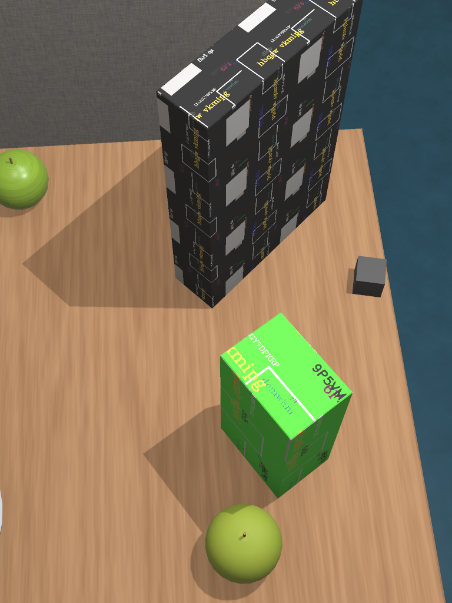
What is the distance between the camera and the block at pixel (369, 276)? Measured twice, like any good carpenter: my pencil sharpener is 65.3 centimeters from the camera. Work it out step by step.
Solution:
Physical size: about 3.2 cm
Edge pixels: (354, 274), (385, 278)
Apparent size = sqrt((385 - 354)^2 + (278 - 274)^2) = 31 px
Focal length: about 870 px
Depth = focal length * physical size / apparent size = 870 * 3.2 / 31 = 89.8 cm
